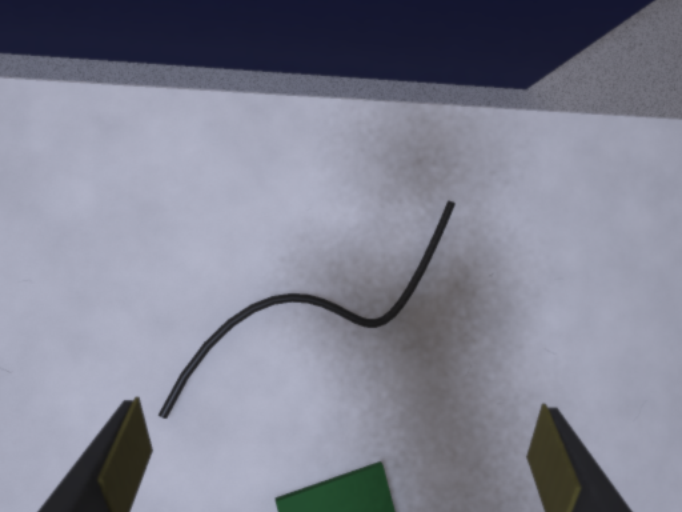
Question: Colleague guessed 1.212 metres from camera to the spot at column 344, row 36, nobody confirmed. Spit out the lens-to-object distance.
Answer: 1.025 metres

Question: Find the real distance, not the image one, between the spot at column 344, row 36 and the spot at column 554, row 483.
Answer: 1.039 metres

